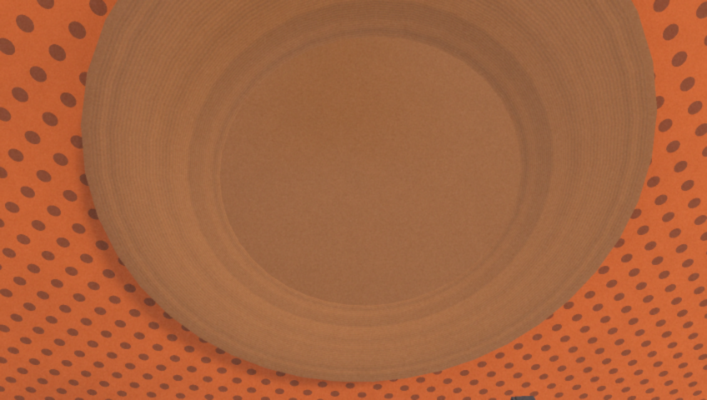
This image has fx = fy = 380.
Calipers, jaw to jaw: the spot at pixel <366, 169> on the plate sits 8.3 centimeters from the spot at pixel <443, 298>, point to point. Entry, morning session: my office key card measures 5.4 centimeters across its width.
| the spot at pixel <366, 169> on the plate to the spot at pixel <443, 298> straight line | 8.3 centimeters |
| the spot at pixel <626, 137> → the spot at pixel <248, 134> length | 14.8 centimeters |
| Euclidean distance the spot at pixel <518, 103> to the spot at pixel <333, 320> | 13.4 centimeters |
